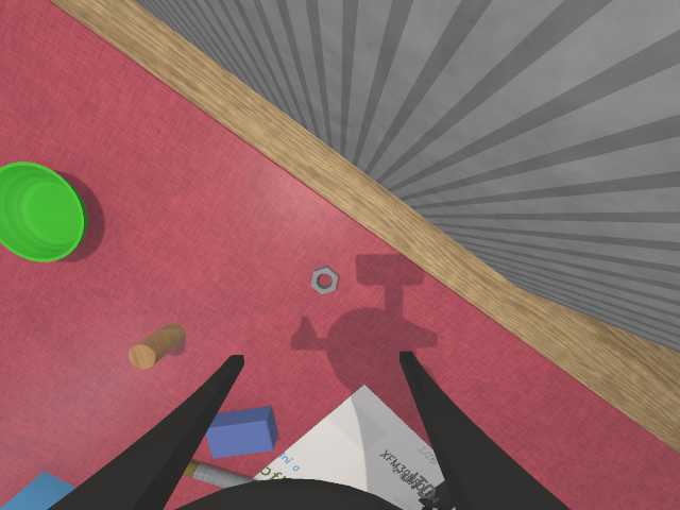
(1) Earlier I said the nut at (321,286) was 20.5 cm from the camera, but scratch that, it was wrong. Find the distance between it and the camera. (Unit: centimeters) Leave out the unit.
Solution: 25.1
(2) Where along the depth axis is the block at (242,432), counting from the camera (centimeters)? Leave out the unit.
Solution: 26.2
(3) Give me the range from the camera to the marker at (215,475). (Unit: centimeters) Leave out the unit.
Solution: 28.5
